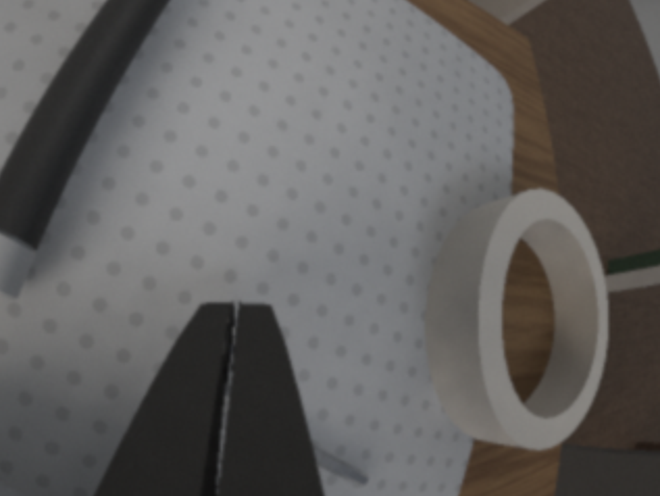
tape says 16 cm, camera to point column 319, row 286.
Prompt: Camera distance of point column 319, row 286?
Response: 16 cm

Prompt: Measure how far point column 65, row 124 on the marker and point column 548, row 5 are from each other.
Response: about 345 cm

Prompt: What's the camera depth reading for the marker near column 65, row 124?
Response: about 10 cm

